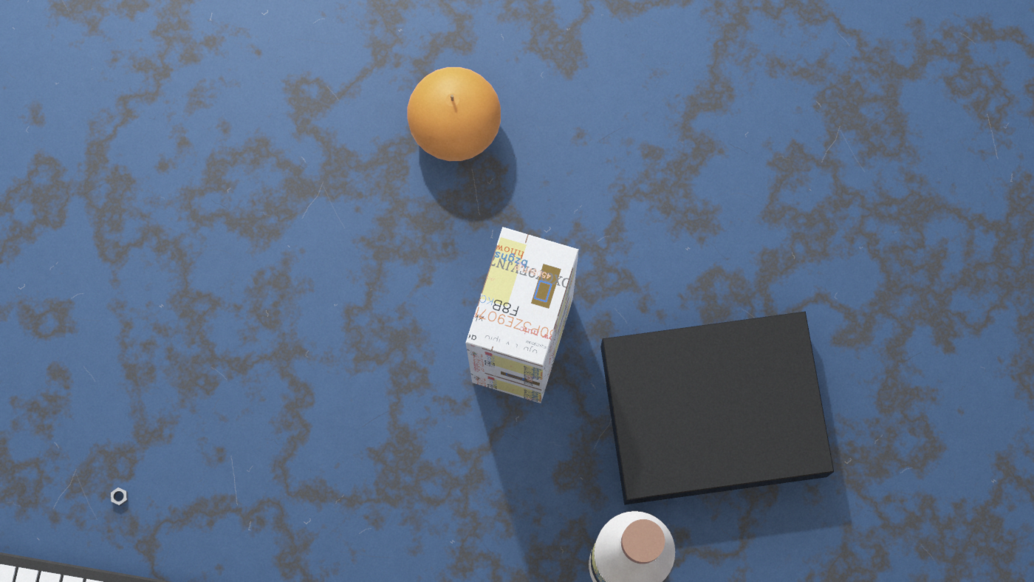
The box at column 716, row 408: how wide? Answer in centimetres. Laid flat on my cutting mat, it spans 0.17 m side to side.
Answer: 17 cm
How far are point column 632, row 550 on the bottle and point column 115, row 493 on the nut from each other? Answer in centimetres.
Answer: about 47 cm
